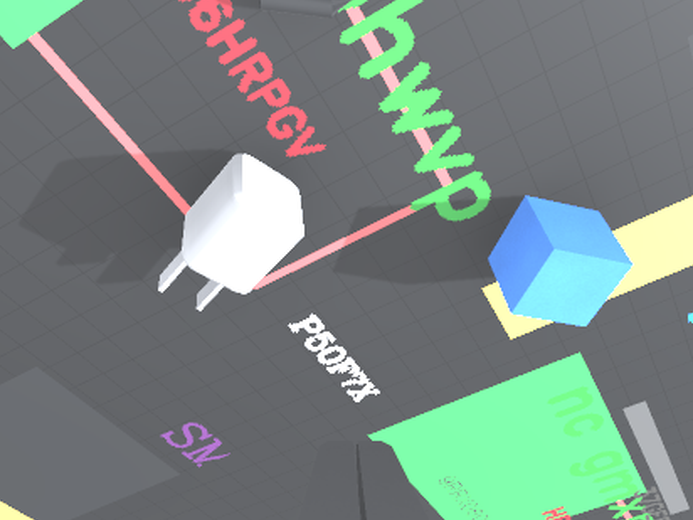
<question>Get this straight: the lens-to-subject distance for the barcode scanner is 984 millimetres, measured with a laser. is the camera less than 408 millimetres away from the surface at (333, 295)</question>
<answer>Yes</answer>
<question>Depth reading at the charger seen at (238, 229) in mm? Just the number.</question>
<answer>170</answer>
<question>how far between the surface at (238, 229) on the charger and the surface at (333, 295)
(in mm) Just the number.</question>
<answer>60</answer>
